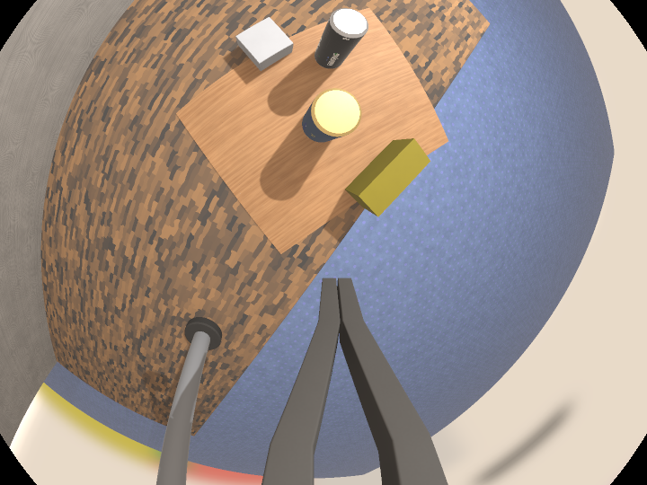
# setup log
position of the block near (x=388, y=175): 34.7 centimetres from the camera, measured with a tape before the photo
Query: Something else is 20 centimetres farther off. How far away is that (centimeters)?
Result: 54.7 centimetres
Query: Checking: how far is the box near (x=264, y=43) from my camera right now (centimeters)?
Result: Roughly 26.9 centimetres
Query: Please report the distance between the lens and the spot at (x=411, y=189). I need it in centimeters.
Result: Roughly 120.1 centimetres
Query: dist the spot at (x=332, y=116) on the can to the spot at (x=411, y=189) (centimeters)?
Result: Roughly 106 centimetres
